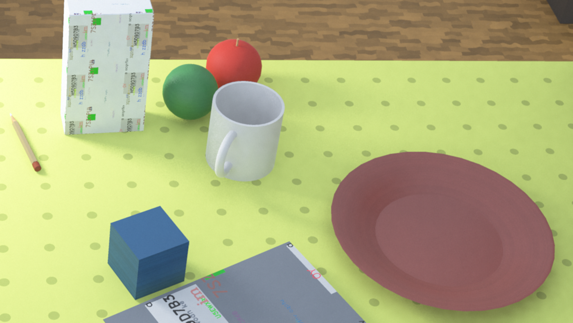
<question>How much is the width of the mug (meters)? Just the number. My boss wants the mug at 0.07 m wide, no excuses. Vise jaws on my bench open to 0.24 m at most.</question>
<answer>0.08</answer>
